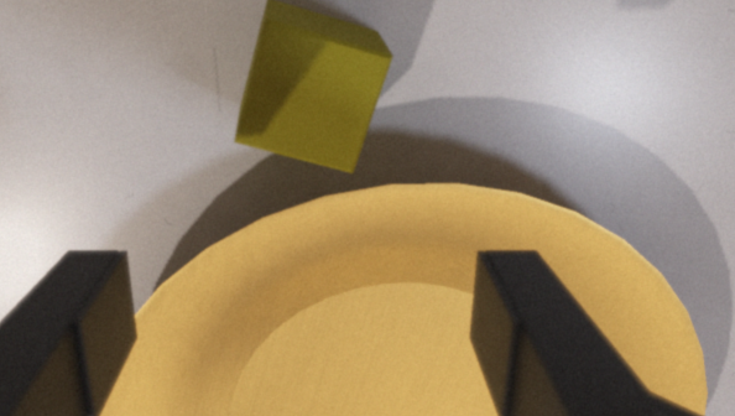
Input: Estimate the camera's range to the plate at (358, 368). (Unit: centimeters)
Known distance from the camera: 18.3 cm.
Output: 18.3
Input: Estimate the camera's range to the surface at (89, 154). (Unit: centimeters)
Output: 15.3
